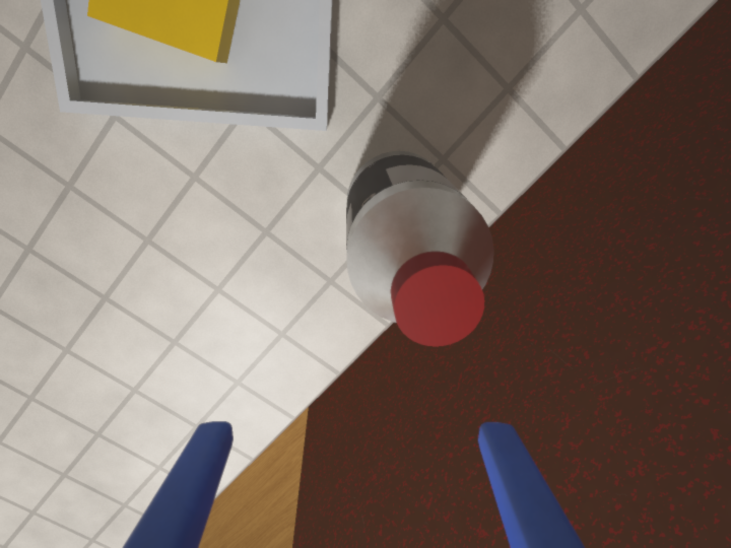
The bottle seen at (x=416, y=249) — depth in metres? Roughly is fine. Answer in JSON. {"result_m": 0.16}
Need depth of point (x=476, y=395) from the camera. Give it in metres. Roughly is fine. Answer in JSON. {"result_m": 0.68}
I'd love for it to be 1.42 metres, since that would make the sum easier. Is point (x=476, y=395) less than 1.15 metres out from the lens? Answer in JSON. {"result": true}
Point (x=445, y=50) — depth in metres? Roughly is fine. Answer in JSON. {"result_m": 0.25}
